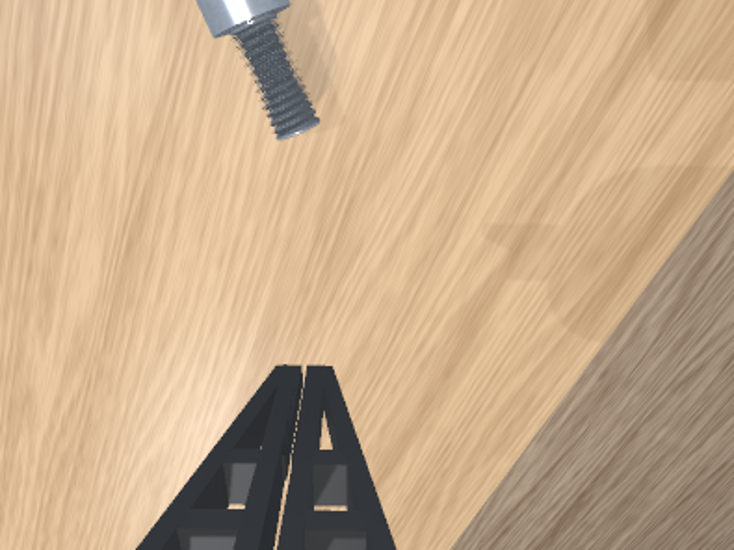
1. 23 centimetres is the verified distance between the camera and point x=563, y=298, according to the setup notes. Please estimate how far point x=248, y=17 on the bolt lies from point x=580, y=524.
roughly 149.7 centimetres
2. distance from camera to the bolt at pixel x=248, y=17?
roughly 15.5 centimetres
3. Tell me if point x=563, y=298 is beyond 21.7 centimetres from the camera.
yes
